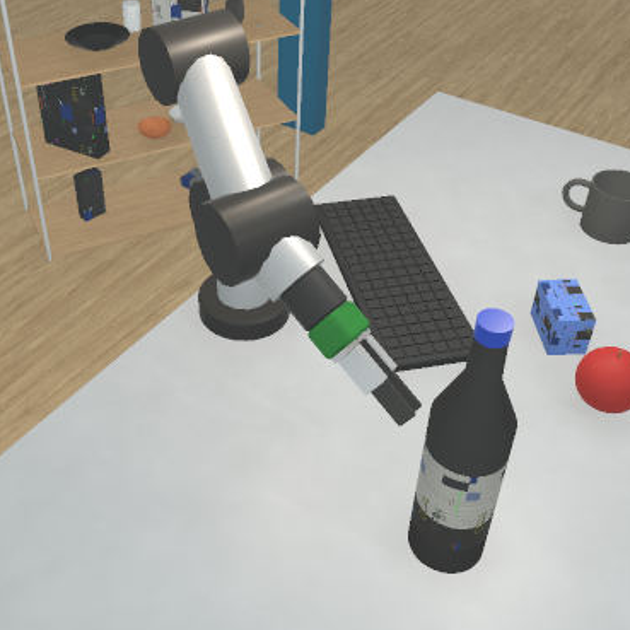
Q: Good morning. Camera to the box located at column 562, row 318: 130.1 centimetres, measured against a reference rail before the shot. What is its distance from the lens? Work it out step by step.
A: Depth ~ 130.1 cm (given)
Answer: 130.1 cm
